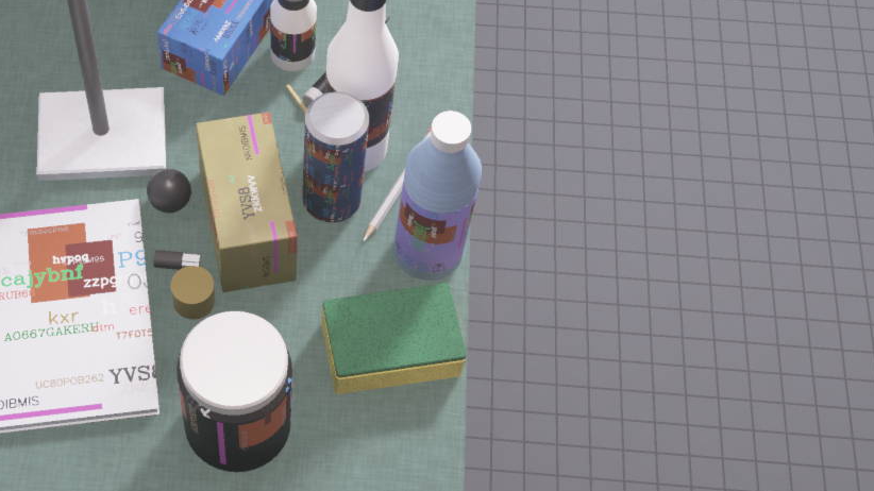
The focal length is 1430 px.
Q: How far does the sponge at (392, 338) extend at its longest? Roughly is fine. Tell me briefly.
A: About 11 cm.
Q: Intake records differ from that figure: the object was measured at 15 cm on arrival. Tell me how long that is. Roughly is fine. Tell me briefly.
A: 15 cm.
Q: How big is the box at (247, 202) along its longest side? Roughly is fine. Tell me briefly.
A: 20 cm.
